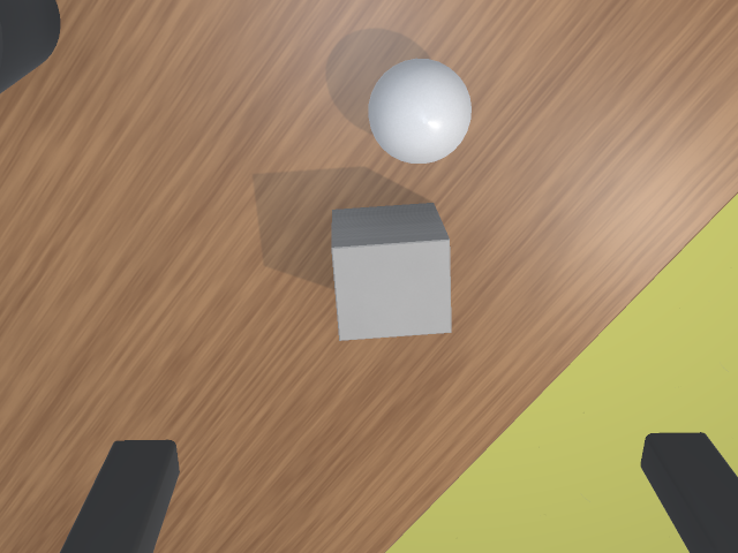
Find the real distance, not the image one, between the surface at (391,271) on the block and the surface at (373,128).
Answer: 65 mm
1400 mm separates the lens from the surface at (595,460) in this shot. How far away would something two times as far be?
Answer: 2800 mm
